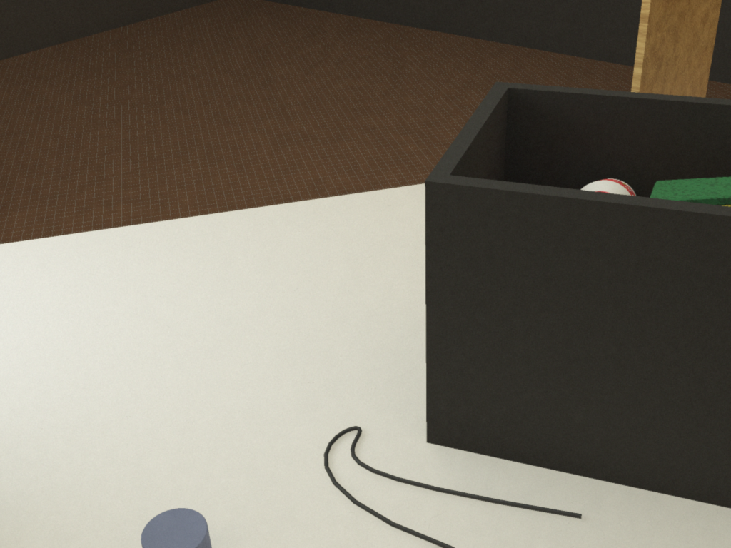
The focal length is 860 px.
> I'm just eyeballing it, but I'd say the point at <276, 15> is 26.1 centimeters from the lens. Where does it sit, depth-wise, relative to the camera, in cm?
439.5 centimeters.
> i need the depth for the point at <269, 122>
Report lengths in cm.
308.5 centimeters.
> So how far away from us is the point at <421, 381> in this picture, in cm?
72.4 centimeters.
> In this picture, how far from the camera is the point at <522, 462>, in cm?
63.6 centimeters.
